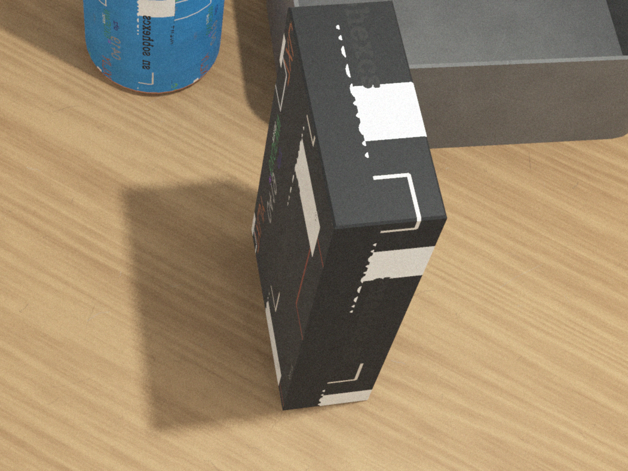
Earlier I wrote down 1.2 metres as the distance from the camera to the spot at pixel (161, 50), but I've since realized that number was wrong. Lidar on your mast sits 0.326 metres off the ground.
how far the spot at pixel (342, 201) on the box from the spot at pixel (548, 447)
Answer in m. 0.202
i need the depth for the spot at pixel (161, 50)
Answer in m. 0.586
